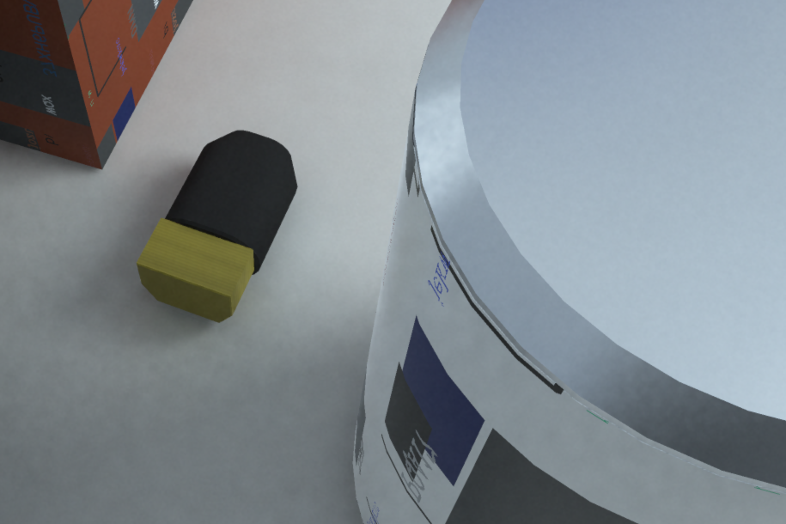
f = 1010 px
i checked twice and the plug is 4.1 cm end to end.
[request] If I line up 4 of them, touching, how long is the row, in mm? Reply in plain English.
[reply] Going by the figure you gave, it's 164 millimeters.
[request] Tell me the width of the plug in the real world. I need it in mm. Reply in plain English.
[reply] In reality, the plug is 21 millimeters wide.
